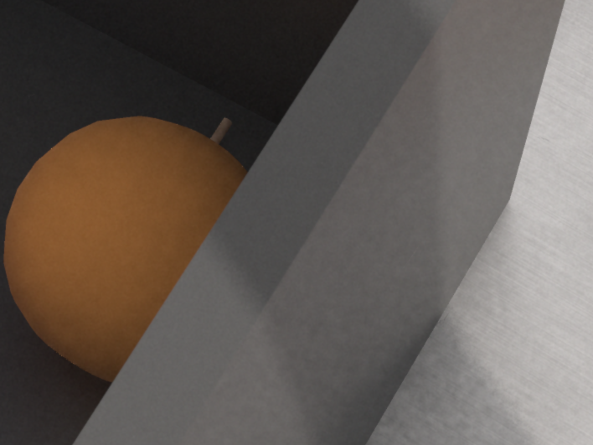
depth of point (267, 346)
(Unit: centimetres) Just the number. 35.7
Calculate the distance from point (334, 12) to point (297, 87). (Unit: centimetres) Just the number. 4.8
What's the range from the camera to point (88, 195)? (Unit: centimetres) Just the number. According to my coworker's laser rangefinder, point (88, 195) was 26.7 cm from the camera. 26.7
